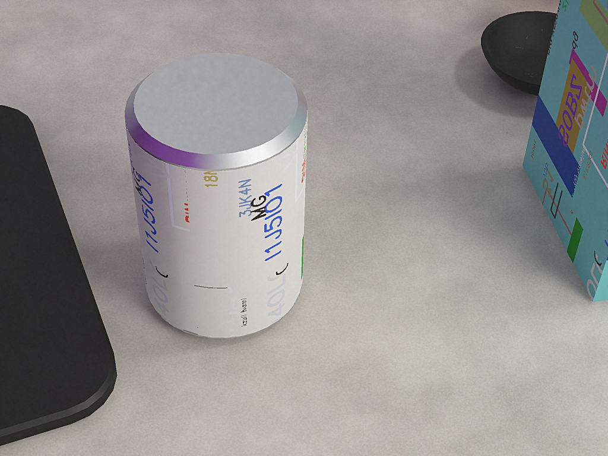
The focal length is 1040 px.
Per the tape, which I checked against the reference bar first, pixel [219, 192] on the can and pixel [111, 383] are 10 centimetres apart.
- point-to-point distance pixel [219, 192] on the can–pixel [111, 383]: 10 centimetres
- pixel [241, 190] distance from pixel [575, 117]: 17 centimetres
